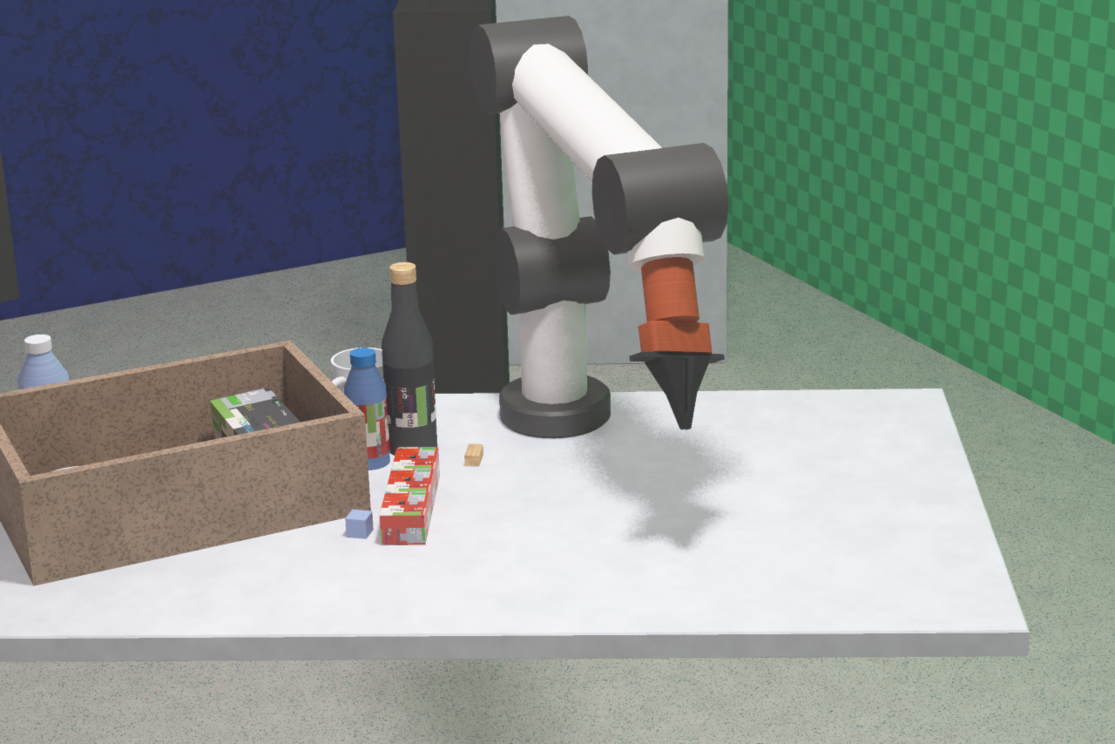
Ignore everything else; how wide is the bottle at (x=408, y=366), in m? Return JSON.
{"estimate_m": 0.06}

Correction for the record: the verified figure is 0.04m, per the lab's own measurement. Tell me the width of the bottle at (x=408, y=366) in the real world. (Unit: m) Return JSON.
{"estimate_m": 0.04}

